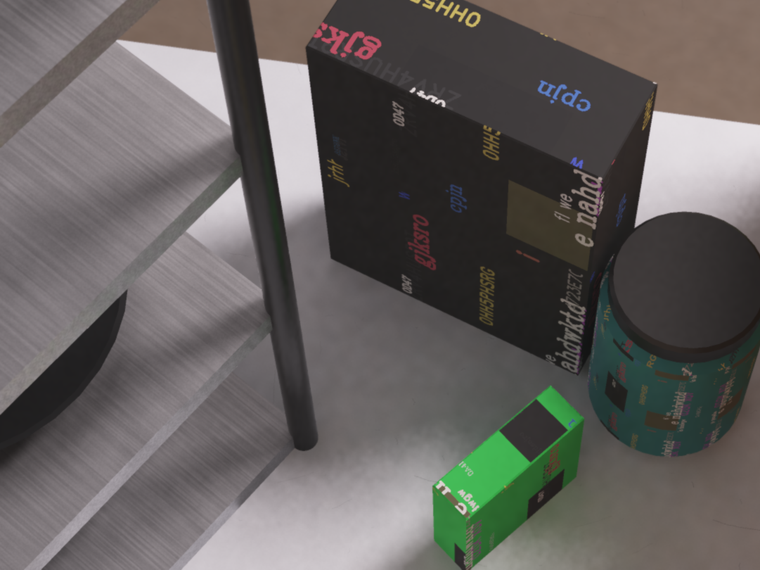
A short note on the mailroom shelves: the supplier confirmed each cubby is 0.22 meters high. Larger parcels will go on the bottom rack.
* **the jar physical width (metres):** 0.081
